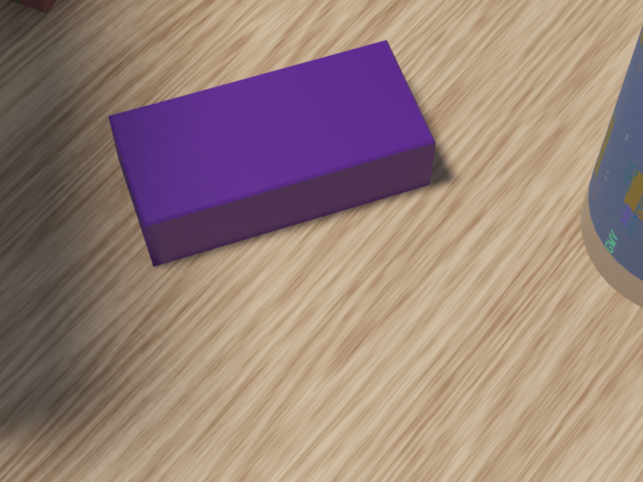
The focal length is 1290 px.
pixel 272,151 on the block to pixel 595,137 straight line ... 119 mm
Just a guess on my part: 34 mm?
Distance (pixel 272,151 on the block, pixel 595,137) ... 119 mm
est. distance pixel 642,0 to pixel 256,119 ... 165 mm
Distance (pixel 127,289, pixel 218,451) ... 65 mm
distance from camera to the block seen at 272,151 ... 420 mm
